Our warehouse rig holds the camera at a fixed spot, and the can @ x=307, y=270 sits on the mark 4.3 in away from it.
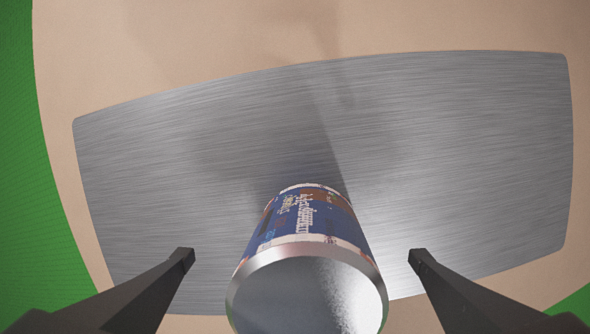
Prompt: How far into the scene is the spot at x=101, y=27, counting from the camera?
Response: It's 8 in away.

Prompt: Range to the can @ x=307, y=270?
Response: It's 4.3 in away.

